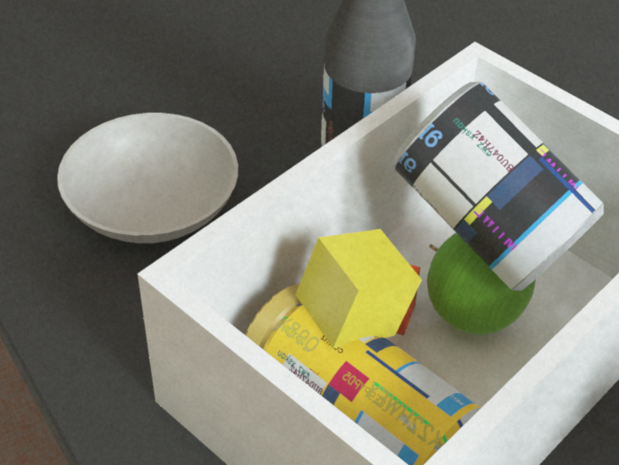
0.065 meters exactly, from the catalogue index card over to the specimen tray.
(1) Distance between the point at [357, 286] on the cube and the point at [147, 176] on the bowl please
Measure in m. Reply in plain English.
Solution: The direct distance between the point at [357, 286] on the cube and the point at [147, 176] on the bowl works out to 0.27 meters.
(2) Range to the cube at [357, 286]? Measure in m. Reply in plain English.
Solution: The range from the camera to the cube at [357, 286] is 0.602 meters.
